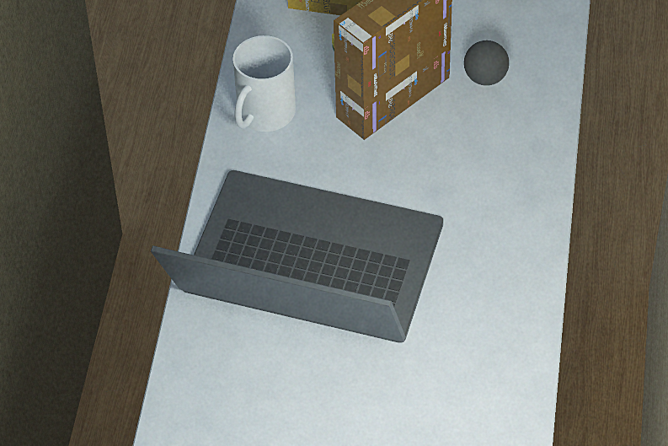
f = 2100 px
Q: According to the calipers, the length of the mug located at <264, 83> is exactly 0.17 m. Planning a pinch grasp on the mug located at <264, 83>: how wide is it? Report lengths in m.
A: 0.1 m
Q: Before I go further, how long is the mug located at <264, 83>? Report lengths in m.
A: It's 0.17 m, as stated.
